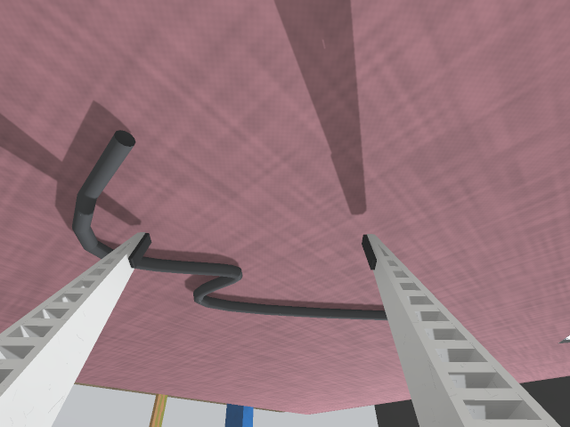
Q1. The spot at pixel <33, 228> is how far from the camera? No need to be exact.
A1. About 0.13 m.

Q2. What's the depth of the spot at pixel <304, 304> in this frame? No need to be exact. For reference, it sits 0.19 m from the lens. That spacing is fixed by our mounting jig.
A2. The answer is 0.19 m.

